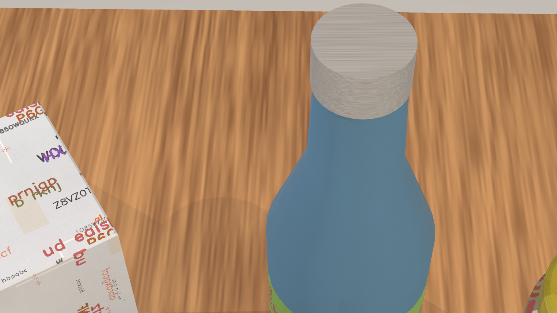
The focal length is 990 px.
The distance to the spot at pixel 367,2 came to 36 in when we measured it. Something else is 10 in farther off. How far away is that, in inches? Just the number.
46
